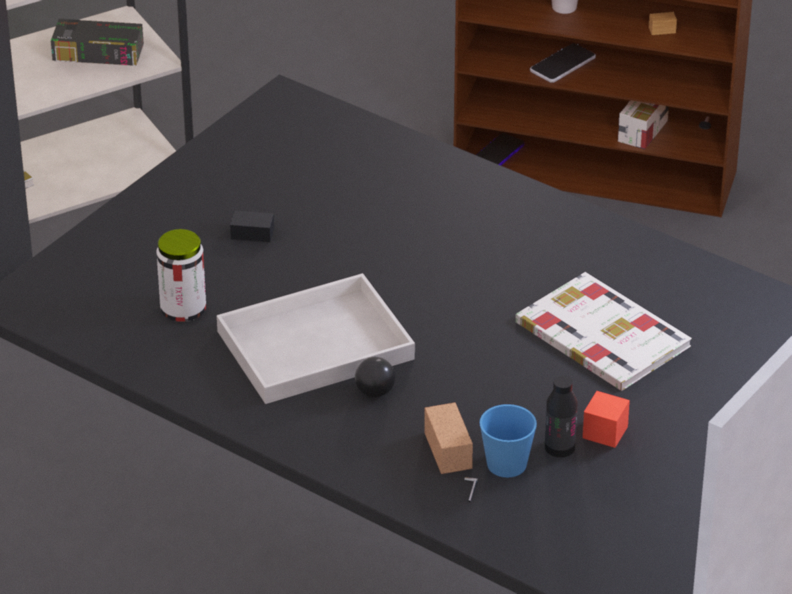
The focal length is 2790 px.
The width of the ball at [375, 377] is 0.2ft.
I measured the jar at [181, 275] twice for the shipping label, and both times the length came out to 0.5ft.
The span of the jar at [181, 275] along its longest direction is 0.5ft.
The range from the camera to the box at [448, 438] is 13.9ft.
